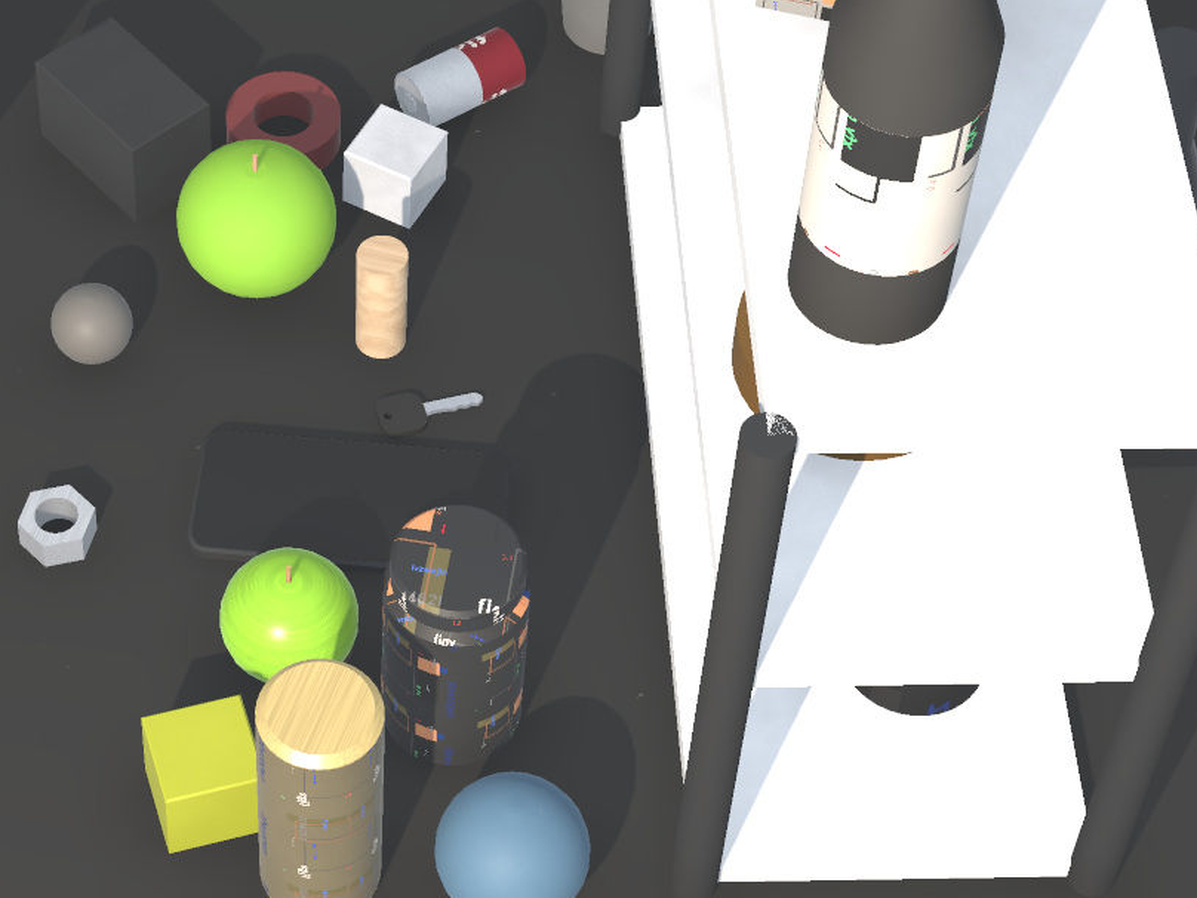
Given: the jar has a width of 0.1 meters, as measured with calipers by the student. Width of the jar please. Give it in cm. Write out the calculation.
Real size: about 10.0 cm (from the question)
No estimate is needed, so the answer is 10.0 cm.
